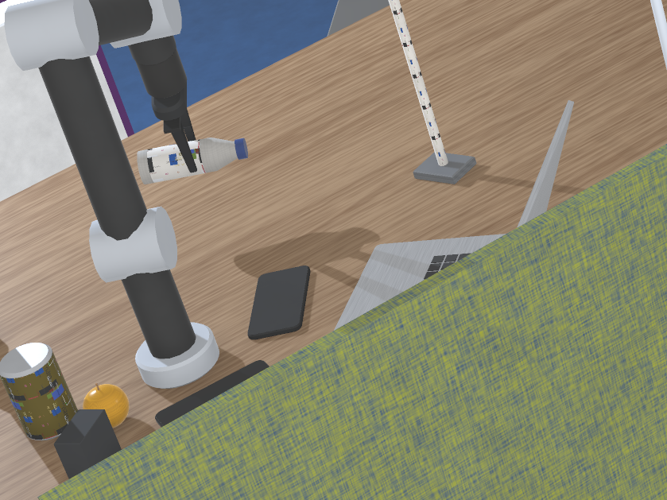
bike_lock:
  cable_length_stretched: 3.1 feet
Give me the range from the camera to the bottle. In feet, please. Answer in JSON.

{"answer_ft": 10.1}

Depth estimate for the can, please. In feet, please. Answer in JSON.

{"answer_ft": 9}

